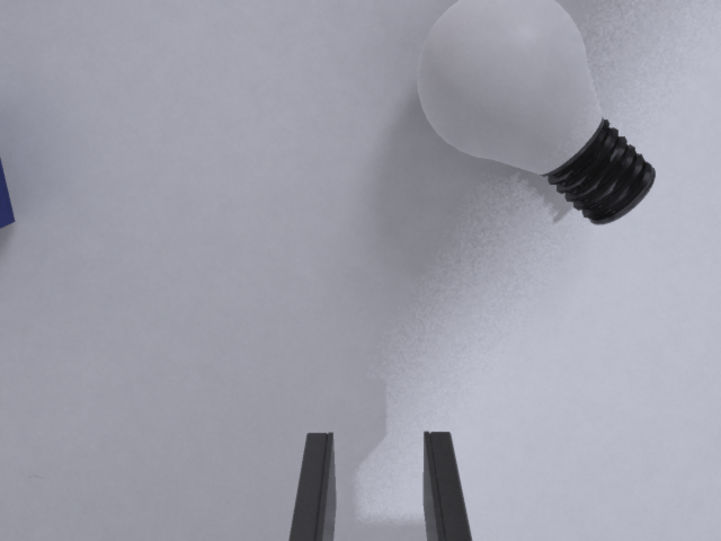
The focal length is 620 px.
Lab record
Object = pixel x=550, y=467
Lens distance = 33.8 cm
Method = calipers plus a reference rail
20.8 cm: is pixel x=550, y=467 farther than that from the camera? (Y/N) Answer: Y
